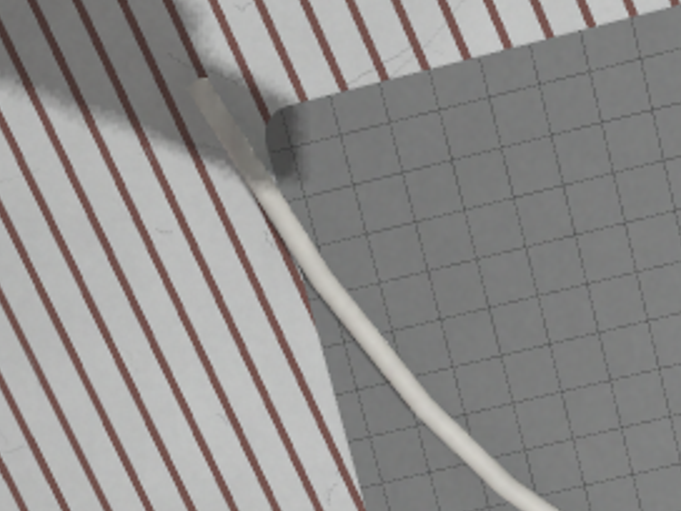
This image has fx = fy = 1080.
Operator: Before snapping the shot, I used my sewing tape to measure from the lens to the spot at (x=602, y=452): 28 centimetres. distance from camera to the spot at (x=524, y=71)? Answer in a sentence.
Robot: The camera is separated from the spot at (x=524, y=71) by 27 centimetres.
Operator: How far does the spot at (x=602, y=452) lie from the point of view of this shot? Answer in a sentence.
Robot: The spot at (x=602, y=452) is at a depth of 28 centimetres.
